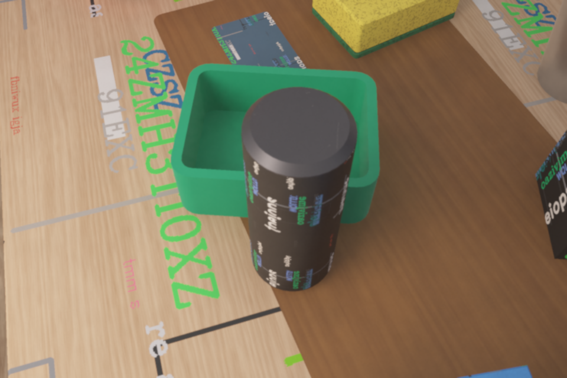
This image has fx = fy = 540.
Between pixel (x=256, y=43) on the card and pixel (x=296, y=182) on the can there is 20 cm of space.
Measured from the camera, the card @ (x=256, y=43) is 36 cm away.
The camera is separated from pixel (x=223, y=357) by 25 cm.
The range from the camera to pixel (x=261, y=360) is 25 cm.
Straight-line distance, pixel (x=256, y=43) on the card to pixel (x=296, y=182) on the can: 20 cm.
